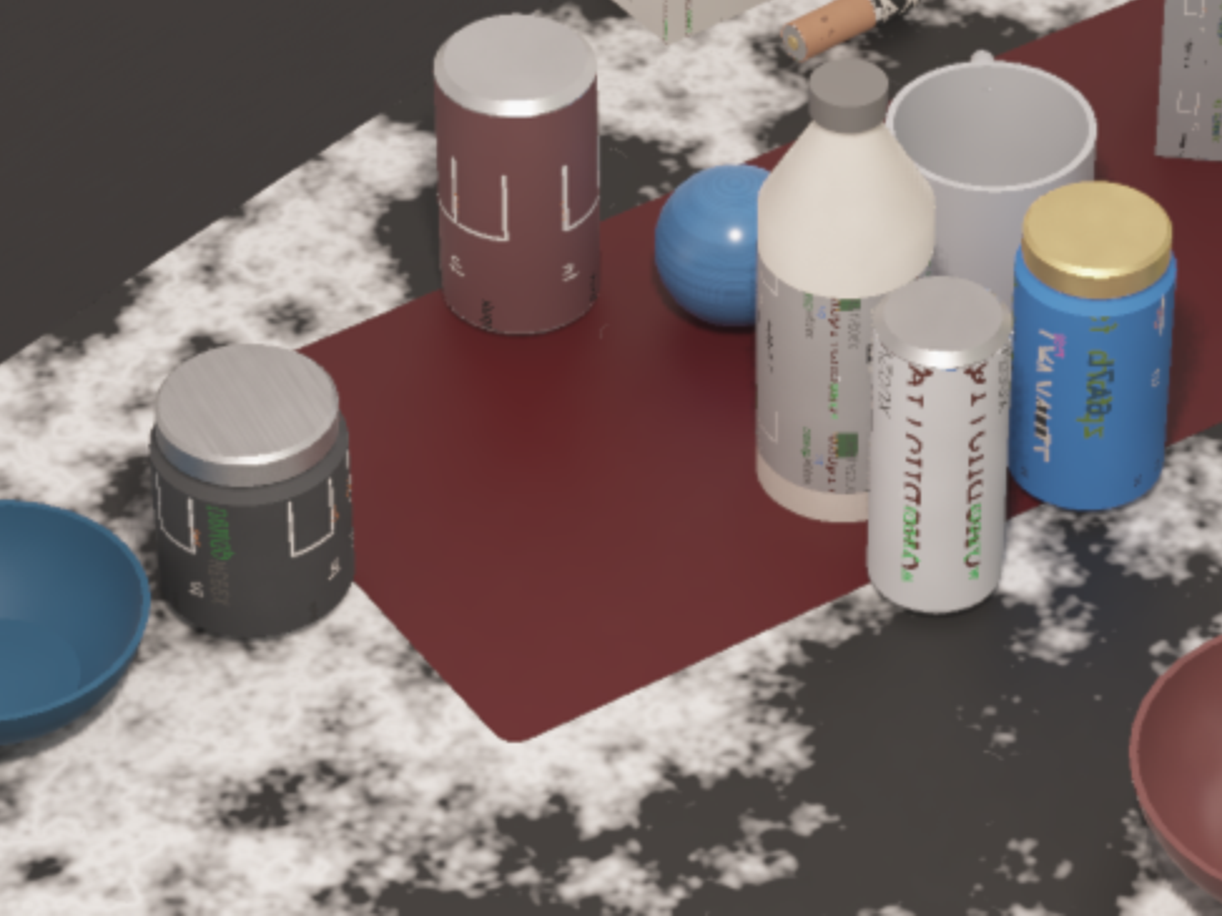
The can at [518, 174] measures 0.07 m across.
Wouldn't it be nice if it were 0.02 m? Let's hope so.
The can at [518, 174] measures 0.07 m across.
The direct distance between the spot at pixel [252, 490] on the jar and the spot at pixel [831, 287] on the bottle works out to 0.24 m.
